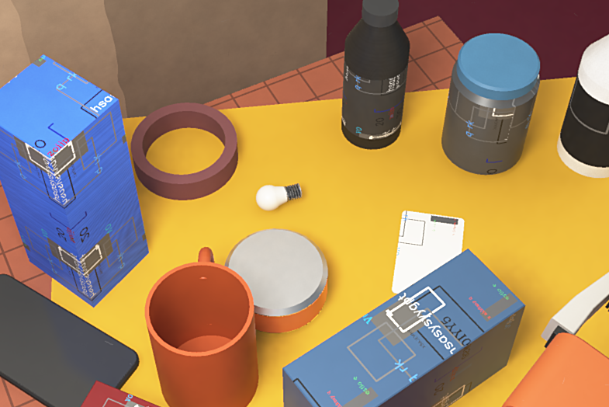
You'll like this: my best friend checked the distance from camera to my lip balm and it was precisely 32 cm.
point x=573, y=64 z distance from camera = 230.2 cm
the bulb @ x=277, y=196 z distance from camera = 91.6 cm
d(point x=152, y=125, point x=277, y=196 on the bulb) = 14.1 cm
